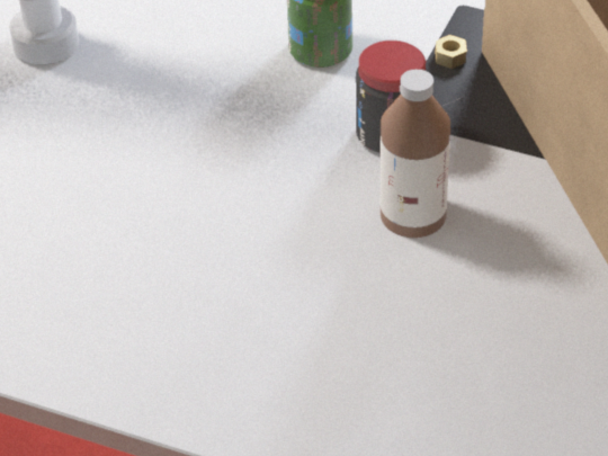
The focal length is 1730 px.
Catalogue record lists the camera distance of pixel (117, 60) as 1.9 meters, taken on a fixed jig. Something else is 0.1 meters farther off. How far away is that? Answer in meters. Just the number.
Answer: 2
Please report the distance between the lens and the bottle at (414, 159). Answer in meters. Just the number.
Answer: 1.62
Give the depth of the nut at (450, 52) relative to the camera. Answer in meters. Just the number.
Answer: 1.87
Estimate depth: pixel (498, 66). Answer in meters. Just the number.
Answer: 1.85
